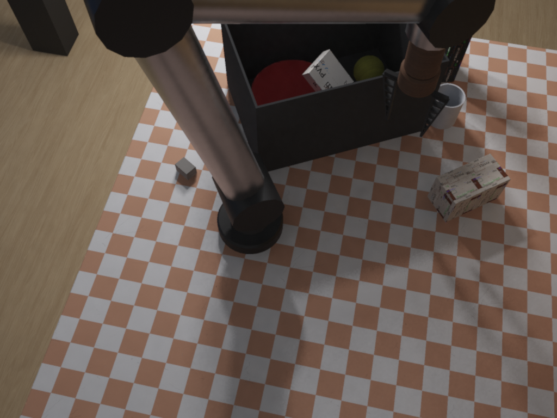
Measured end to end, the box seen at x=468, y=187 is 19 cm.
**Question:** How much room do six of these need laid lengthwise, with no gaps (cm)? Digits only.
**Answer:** 114

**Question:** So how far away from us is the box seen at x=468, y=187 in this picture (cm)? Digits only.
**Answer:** 140

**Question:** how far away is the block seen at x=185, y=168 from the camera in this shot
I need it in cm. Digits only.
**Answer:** 150

